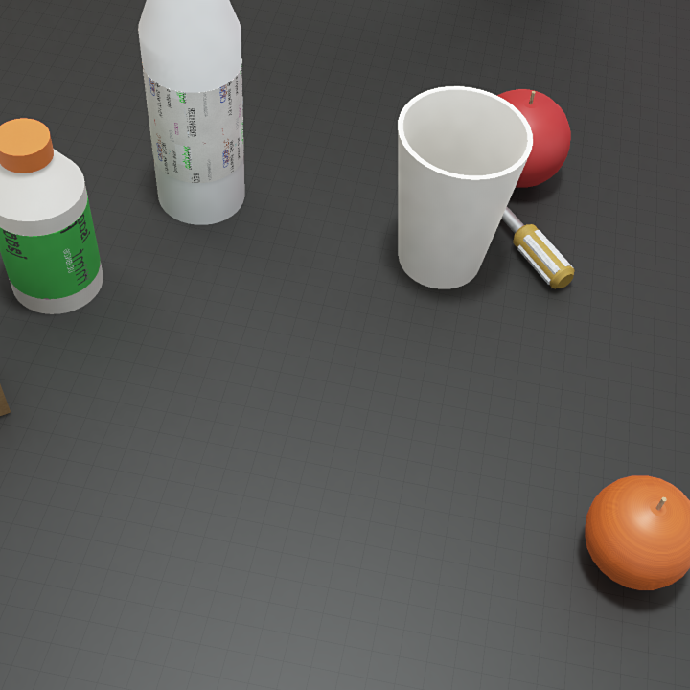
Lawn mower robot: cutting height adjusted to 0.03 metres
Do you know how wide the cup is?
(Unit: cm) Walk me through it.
Distance ≈ 61.3 cm
Edges: (398, 187), (514, 187)
Size in pixels = 514 - 398 = 116 px
Focal length ≈ 1010 px
True size = distance × size in pixels / focal length = 61.3 × 116 / 1010 = 7.0 cm
